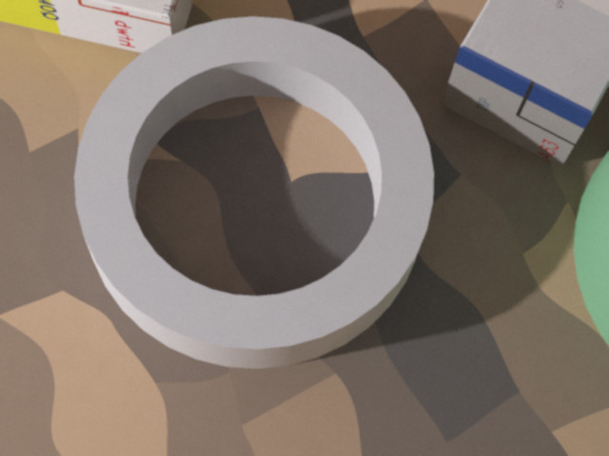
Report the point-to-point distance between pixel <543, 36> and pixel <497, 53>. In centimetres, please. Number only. 1.6
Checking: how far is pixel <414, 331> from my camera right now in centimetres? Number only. 37.9
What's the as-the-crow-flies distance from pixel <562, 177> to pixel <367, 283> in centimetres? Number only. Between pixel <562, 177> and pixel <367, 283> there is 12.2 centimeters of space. 12.2
